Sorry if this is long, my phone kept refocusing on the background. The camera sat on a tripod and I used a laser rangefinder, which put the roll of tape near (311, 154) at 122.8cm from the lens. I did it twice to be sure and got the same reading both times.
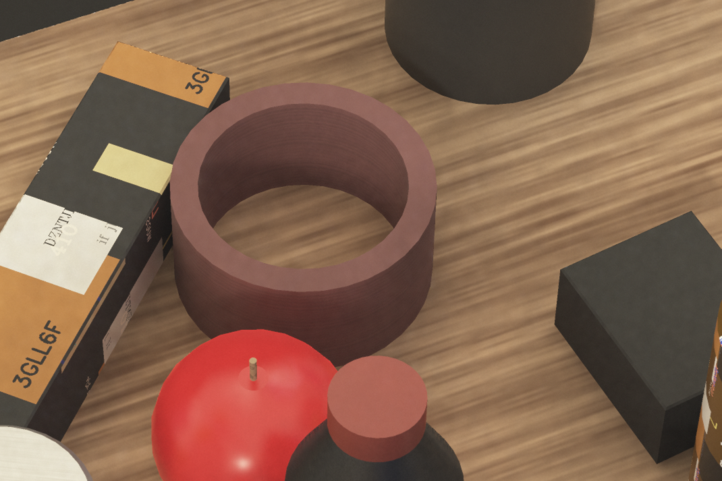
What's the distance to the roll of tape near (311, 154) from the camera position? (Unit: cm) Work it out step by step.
Depth = 122.8 cm (from the question)
No estimate is needed, so the answer is 122.8 cm.
